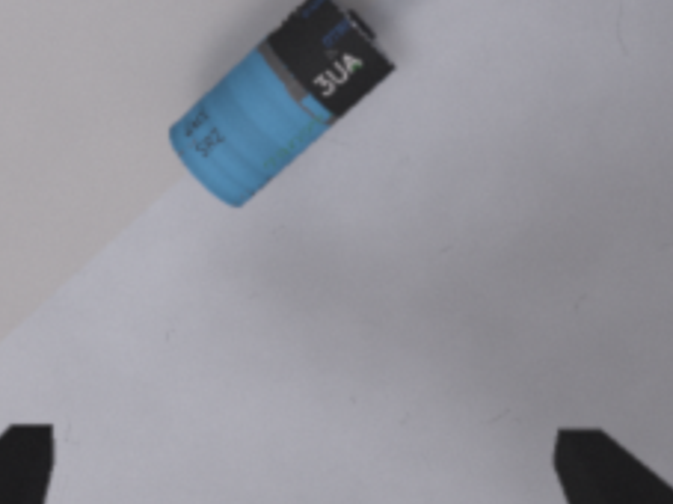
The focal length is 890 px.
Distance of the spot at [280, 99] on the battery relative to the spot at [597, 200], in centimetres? ~9.6 centimetres.
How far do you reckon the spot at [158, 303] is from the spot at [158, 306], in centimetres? ~0.1 centimetres.
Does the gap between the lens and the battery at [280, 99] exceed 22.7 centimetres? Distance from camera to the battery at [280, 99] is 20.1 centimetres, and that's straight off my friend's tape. No.
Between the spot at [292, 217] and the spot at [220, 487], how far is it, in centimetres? ~9.5 centimetres.
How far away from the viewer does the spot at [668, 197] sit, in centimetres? ~25.2 centimetres.
